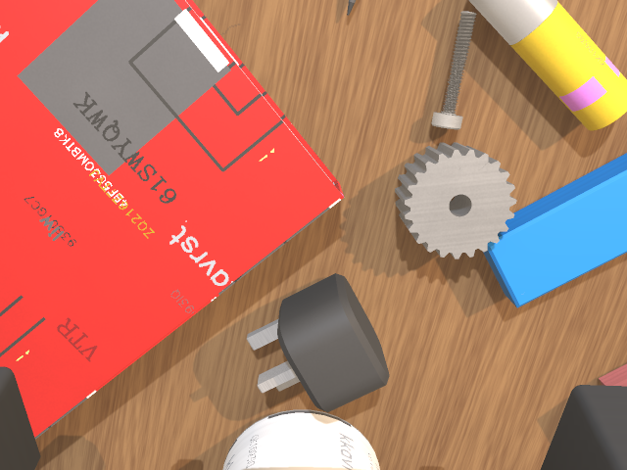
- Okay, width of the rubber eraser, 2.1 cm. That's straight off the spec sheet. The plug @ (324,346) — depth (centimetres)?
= 20.6
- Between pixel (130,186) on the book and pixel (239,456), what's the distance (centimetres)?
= 12.3
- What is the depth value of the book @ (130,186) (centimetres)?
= 20.4
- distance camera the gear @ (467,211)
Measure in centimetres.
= 21.6
